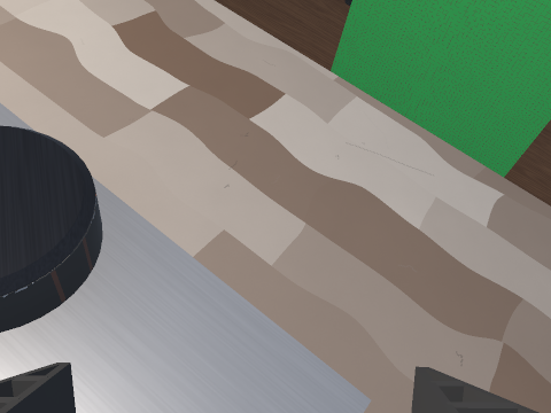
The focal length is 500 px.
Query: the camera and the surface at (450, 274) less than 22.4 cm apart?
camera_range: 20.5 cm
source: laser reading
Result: yes
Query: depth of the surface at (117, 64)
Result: approx. 24.9 cm
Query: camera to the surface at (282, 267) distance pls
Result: approx. 19.4 cm
